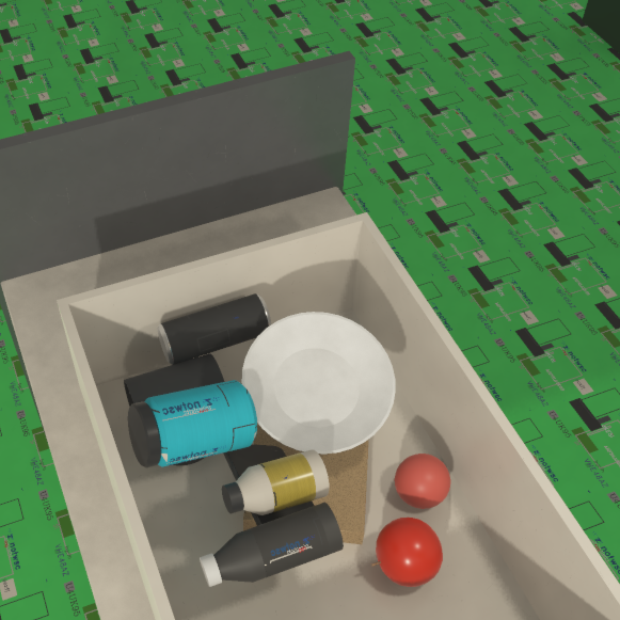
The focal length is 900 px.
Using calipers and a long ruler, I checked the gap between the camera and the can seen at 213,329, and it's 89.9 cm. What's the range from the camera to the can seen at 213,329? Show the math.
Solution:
Depth = 89.9 cm (from the question)
So the depth is 89.9 cm.
